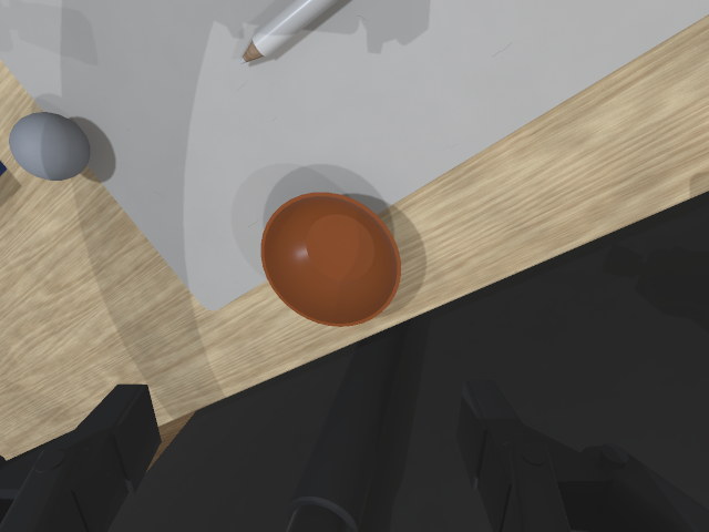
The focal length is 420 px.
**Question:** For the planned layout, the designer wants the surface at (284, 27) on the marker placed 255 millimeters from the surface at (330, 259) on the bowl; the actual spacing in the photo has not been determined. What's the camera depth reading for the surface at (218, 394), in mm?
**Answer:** about 486 millimeters

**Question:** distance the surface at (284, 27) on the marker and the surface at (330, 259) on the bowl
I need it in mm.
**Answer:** about 179 millimeters

